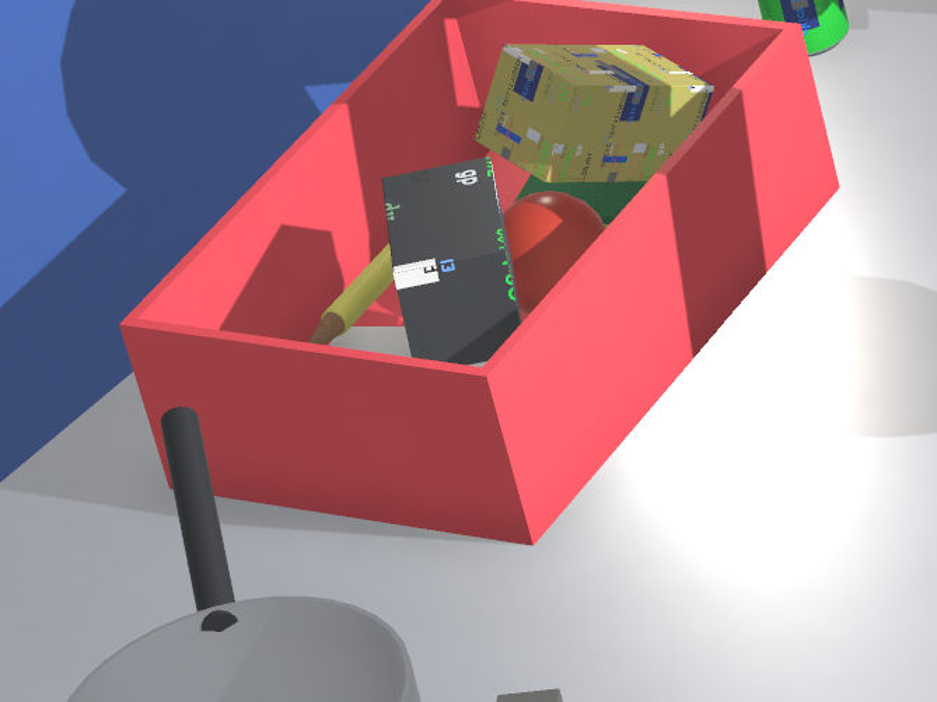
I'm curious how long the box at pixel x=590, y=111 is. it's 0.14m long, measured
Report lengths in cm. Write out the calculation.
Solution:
Real size = 14.0 cm (given)
There's nothing to calculate: the length is 14.0 cm.
